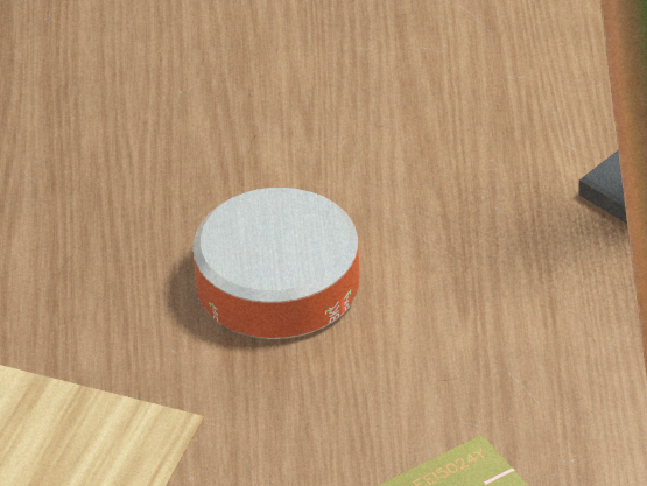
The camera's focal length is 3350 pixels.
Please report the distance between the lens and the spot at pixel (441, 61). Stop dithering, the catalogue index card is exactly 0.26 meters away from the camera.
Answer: Approximately 1.87 meters.
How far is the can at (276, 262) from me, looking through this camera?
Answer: Approximately 1.71 meters.
